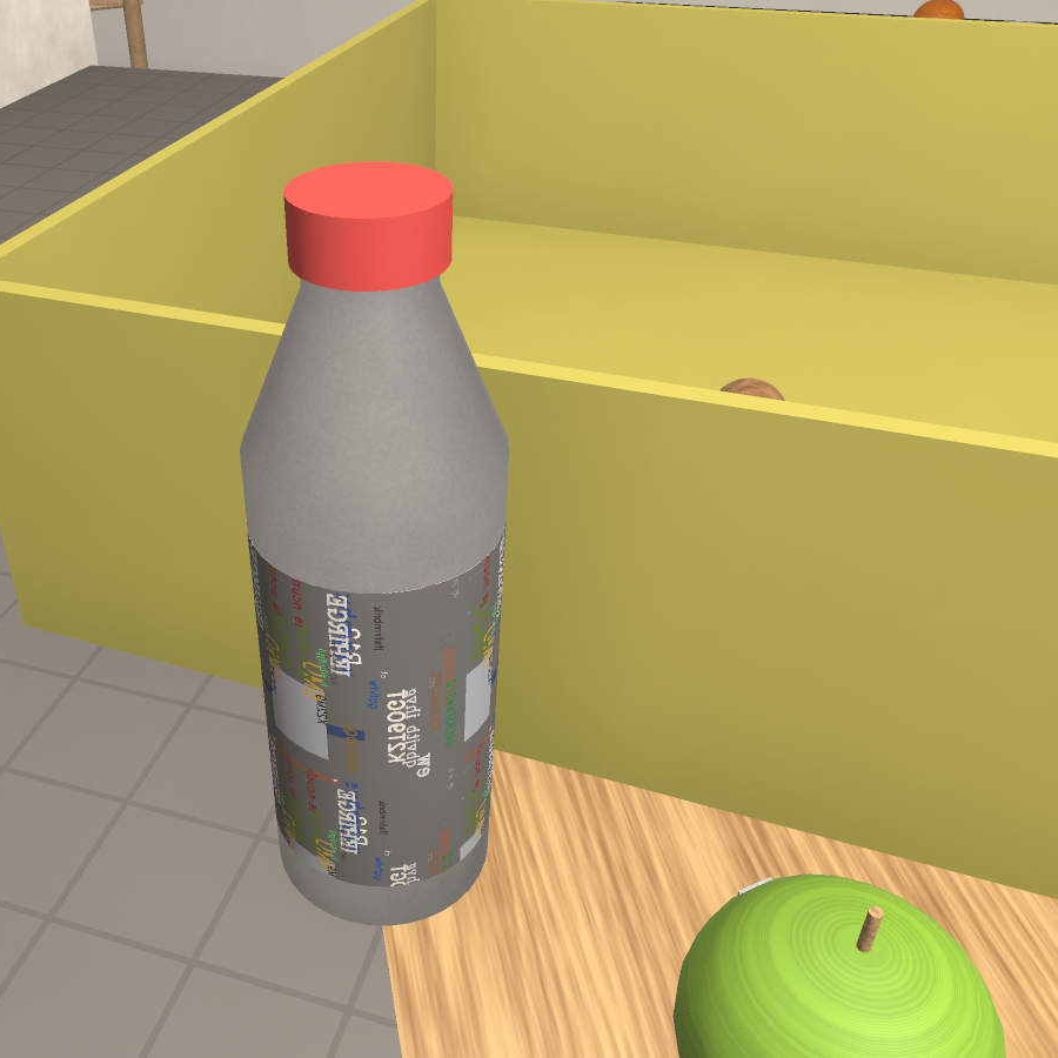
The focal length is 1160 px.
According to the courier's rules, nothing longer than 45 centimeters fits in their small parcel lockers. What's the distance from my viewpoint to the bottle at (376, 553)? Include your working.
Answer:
Real size ≈ 5.2 cm
Edges: (248, 543), (503, 543)
Size in pixels = 503 - 248 = 255 px
Distance from the camera = focal length * real size / size in pixels = 1160 * 5.2 / 255 = 23.7 cm
